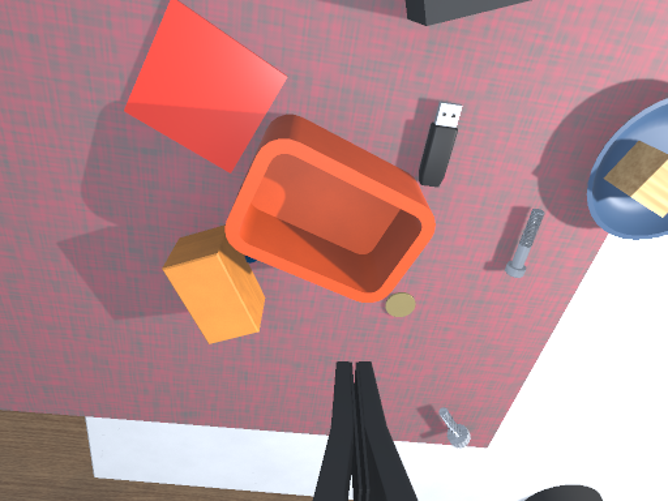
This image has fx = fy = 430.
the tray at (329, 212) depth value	26.7 centimeters
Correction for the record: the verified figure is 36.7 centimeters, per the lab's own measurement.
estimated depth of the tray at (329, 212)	36.7 centimeters
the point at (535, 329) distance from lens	44.9 centimeters
